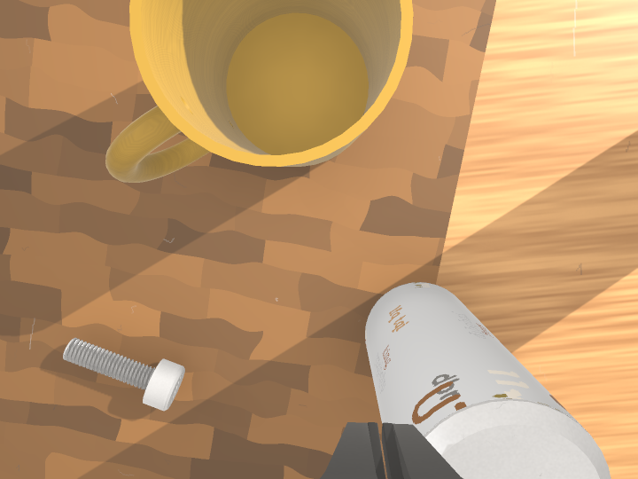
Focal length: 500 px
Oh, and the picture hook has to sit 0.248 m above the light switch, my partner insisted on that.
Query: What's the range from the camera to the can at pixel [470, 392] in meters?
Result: 0.129 m
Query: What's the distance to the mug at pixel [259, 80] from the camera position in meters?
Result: 0.234 m
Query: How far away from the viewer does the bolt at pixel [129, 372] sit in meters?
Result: 0.244 m
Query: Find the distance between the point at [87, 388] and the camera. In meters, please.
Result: 0.263 m
